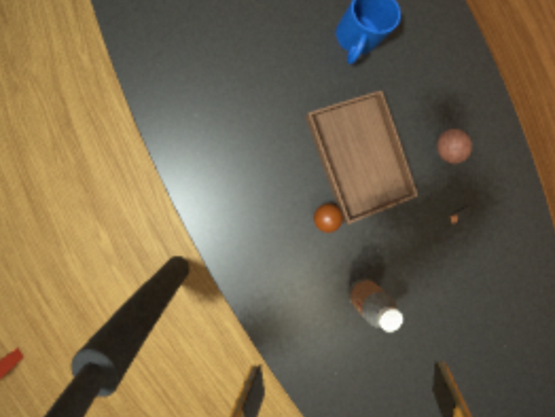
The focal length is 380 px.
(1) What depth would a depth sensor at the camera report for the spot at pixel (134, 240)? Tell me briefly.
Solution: Seen from the camera, the spot at pixel (134, 240) lies at a depth of 133.5 centimetres.
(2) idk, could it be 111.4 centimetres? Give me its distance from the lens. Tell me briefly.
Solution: The spot at pixel (134, 240) is at a depth of 133.5 centimetres.
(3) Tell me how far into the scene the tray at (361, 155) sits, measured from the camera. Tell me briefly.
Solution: In camera coordinates, the tray at (361, 155) has a depth of 56.4 centimetres.
